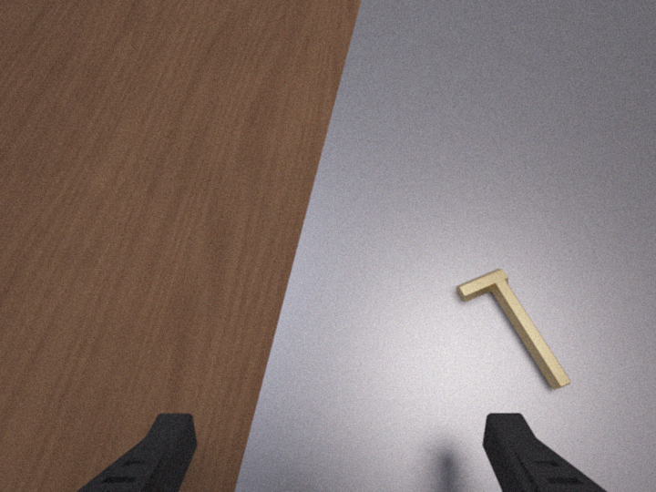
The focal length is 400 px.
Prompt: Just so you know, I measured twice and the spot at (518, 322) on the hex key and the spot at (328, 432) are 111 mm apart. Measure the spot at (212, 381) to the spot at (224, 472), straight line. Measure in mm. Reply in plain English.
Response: The Euclidean distance from the spot at (212, 381) to the spot at (224, 472) measures 44 mm.

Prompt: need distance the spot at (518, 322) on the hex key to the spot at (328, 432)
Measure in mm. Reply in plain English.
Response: The straight-line distance between the spot at (518, 322) on the hex key and the spot at (328, 432) is 111 mm.

